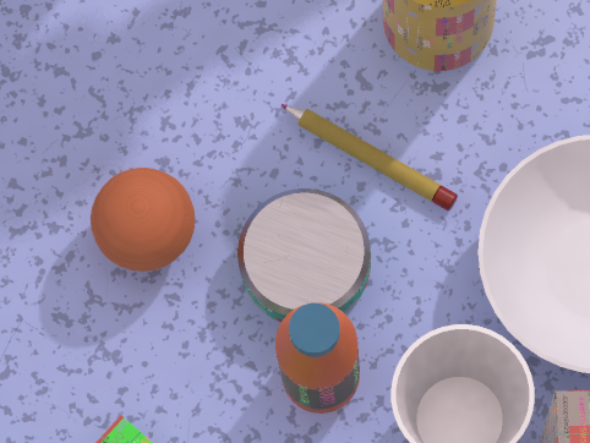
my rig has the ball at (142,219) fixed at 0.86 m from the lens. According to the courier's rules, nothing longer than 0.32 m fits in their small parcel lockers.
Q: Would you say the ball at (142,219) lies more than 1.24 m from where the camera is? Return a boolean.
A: false
